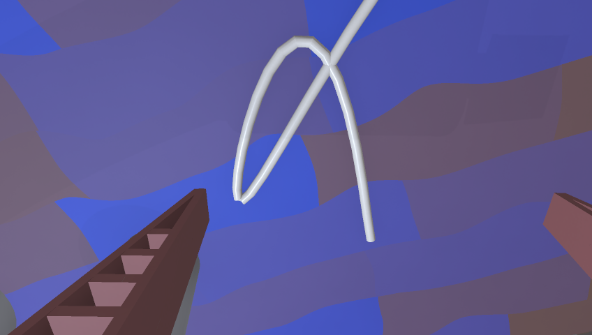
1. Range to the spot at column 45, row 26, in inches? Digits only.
6.4
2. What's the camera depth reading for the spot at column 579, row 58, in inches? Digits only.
6.4
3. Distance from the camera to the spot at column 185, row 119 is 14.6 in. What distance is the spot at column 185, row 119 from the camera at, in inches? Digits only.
14.6
